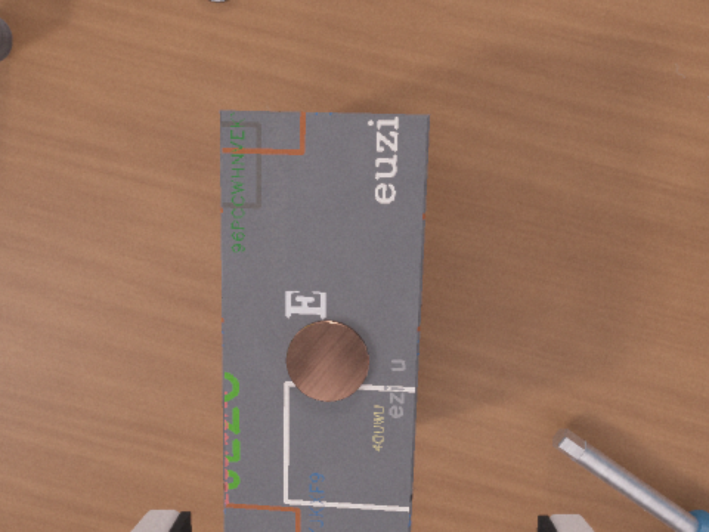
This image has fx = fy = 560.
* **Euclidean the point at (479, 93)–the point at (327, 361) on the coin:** 132 mm
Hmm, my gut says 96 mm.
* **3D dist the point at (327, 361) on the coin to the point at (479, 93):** 132 mm
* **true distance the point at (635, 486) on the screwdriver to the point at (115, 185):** 252 mm
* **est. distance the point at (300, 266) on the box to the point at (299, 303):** 10 mm
